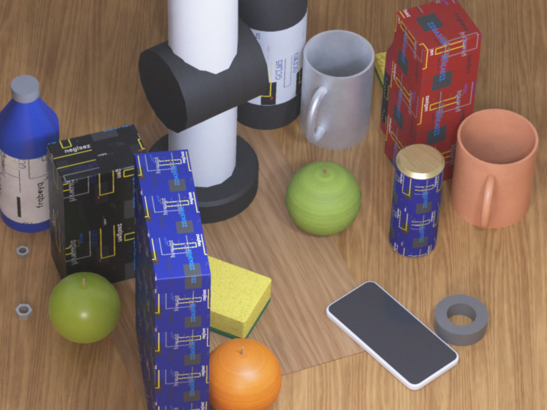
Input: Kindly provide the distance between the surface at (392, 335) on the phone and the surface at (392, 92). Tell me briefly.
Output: The distance is about 1 ft.
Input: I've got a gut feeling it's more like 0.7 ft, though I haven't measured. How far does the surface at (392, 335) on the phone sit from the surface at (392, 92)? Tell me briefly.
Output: approx 1 ft
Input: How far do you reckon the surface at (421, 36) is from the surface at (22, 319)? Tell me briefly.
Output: roughly 1.7 ft
